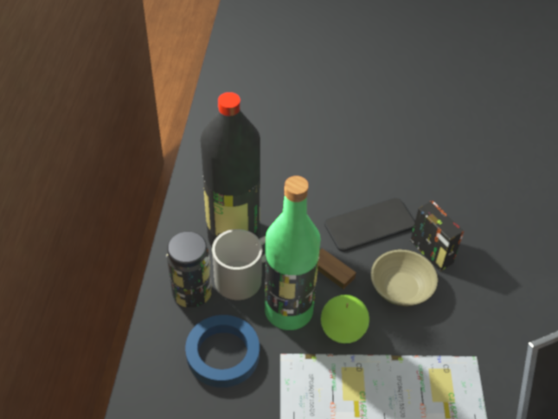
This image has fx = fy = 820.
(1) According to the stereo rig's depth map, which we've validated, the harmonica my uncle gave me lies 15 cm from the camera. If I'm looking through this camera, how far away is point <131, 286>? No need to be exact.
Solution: I'd estimate 220 cm.
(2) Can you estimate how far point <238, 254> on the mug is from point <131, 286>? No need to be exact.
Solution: Somewhere around 93 cm.
